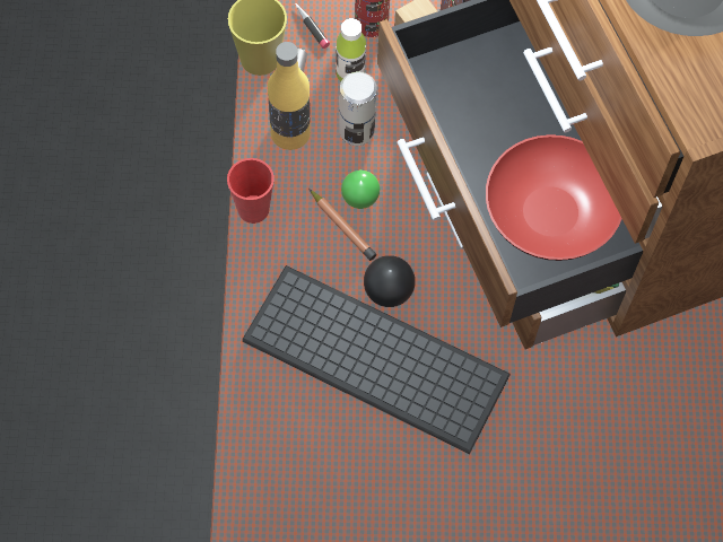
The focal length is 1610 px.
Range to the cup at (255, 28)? About 8.1 feet
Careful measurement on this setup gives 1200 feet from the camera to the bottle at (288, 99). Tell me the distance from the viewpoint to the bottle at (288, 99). I think there's been a mix-up: it looks like 7.5 feet, not 1200 feet.
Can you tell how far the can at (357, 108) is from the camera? About 7.6 feet
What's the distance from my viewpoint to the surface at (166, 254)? About 10.8 feet
